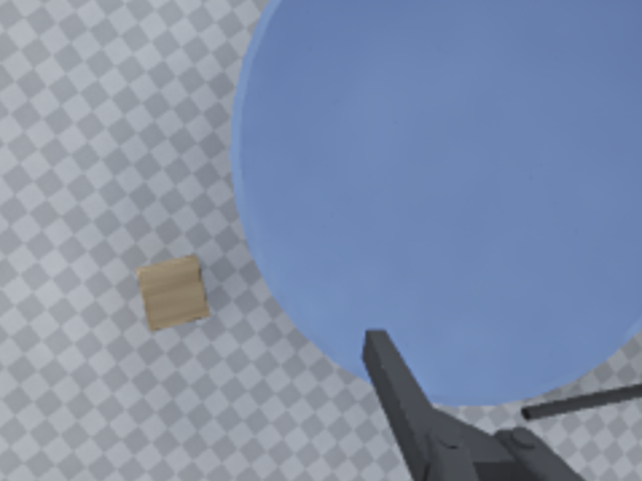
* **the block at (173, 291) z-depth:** 0.205 metres
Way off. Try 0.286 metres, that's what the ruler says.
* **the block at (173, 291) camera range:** 0.286 metres
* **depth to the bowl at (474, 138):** 0.35 metres
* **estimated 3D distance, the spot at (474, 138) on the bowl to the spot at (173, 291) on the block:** 0.187 metres
